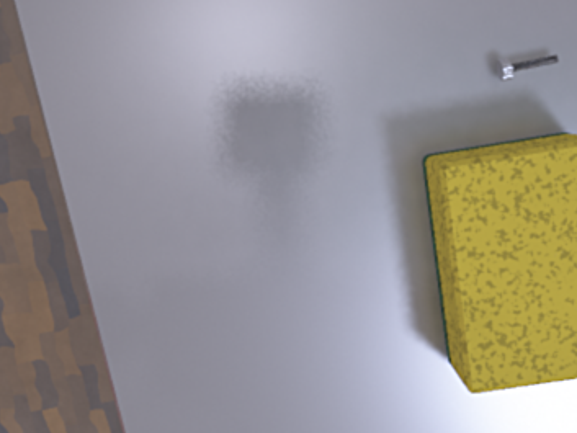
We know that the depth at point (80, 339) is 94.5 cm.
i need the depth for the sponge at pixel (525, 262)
roughly 25.3 cm
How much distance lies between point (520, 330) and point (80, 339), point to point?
roughly 78.3 cm
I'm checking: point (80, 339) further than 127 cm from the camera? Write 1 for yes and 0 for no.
0
